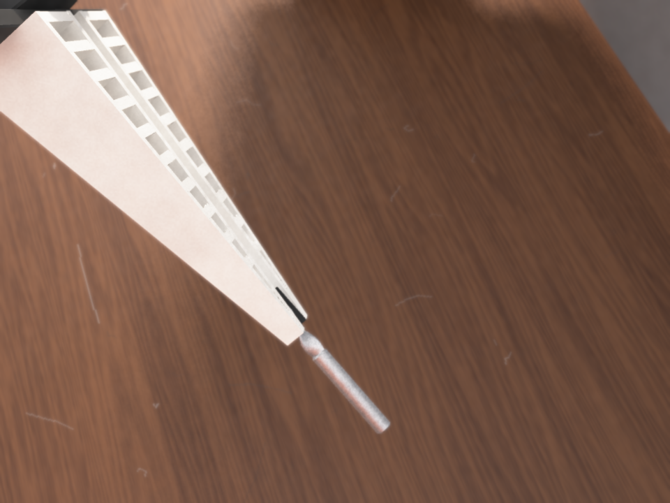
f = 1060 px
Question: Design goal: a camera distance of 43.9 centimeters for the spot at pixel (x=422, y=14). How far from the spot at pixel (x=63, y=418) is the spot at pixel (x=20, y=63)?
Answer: Roughly 27.3 centimeters

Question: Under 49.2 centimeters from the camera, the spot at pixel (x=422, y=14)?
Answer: Nope

